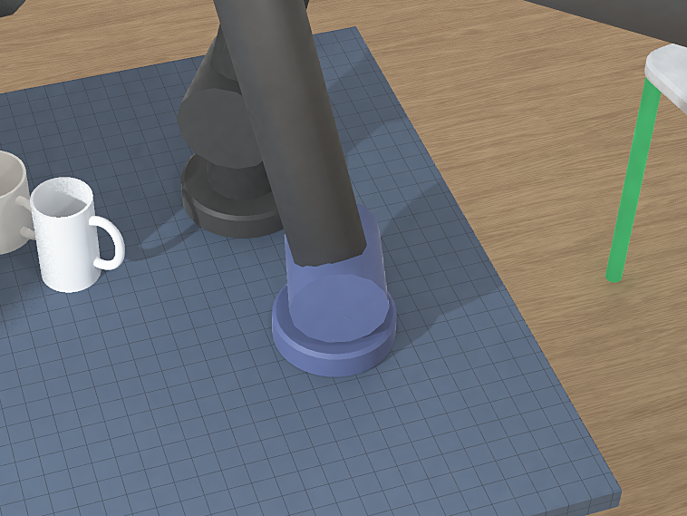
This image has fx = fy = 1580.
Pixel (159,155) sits 1.88 metres from the camera.
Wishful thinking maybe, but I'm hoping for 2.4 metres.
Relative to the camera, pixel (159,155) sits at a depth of 1.88 metres.
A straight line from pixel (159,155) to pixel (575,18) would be 1.54 metres long.
